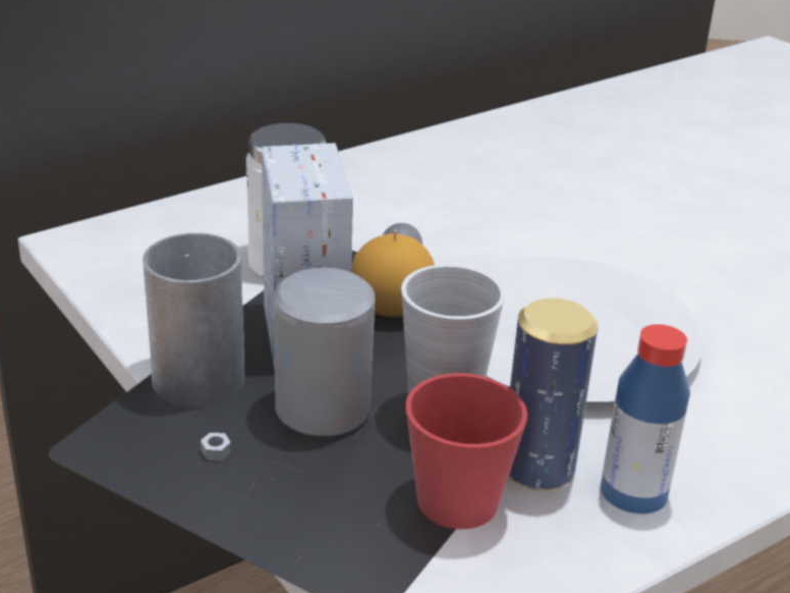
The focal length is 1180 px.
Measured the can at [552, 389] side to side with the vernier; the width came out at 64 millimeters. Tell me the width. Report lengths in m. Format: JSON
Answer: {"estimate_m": 0.064}
